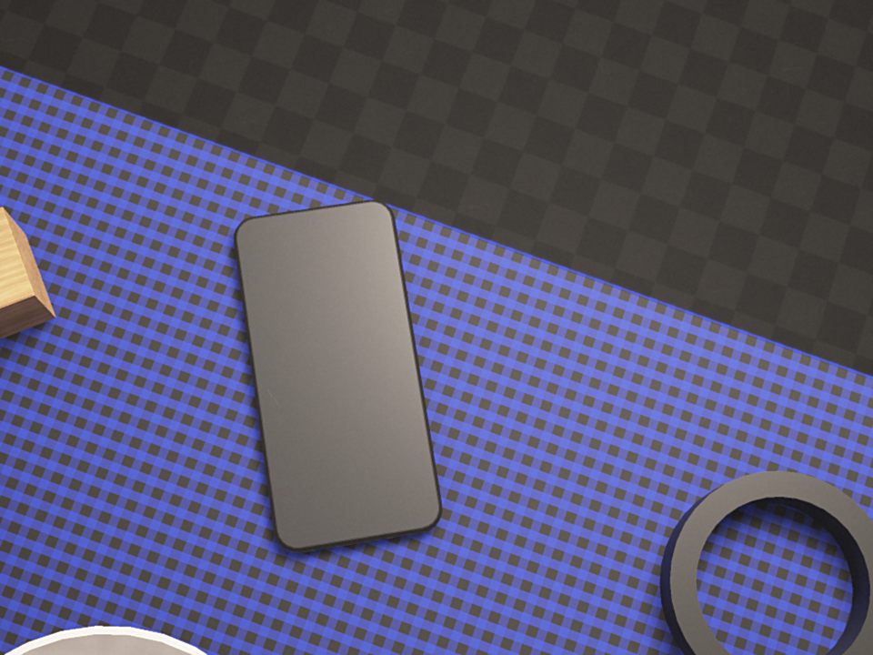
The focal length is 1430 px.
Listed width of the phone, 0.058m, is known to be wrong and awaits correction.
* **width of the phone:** 0.076m.
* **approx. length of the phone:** 0.156m.
